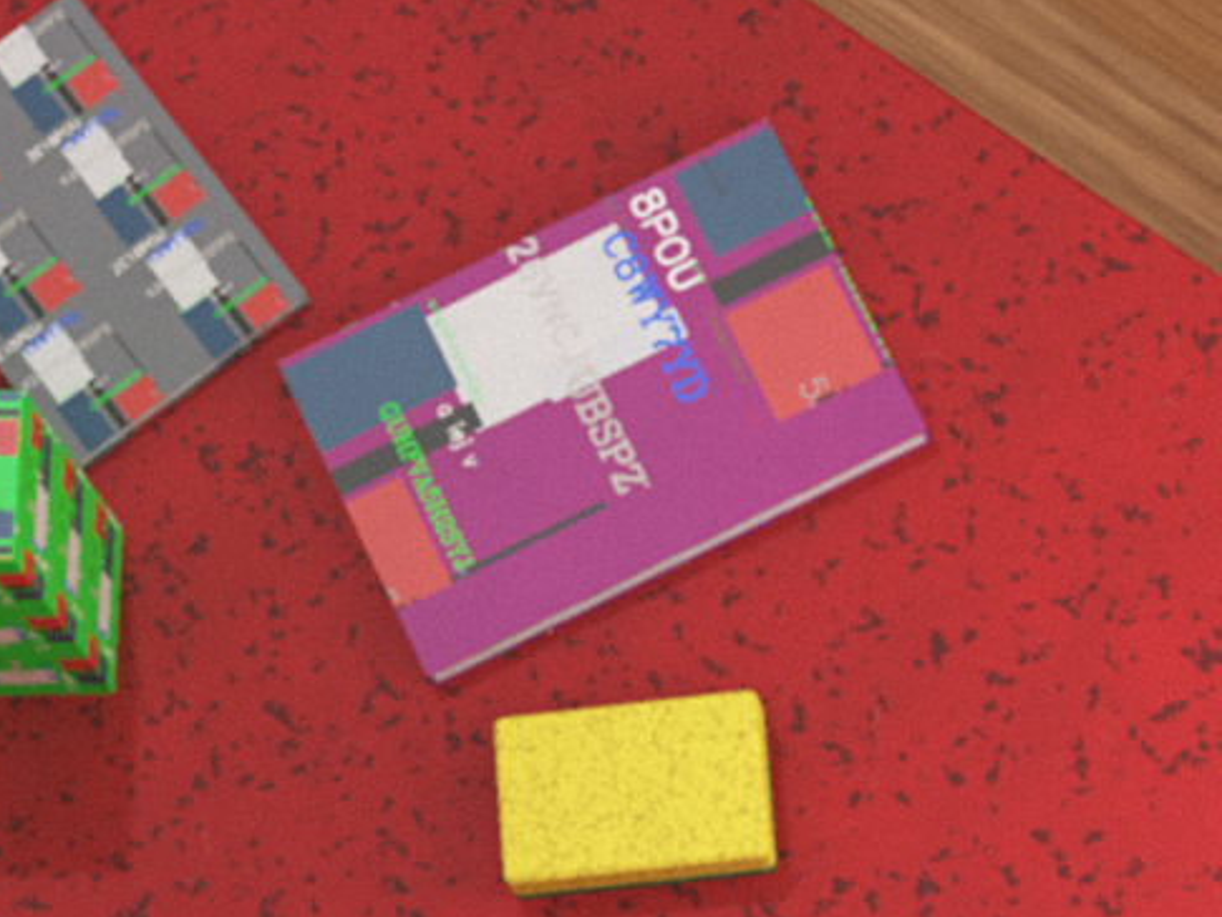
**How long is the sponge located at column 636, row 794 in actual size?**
0.11 metres

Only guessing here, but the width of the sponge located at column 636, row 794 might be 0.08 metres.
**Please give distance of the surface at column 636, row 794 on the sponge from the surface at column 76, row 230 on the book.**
0.36 metres

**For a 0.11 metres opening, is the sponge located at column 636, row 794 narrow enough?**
yes

